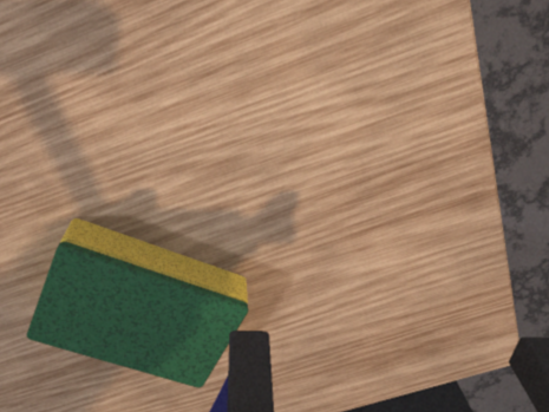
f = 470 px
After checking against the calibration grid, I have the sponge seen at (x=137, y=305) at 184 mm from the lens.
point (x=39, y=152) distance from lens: 170 mm.
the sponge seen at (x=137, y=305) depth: 184 mm.
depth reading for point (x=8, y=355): 219 mm.
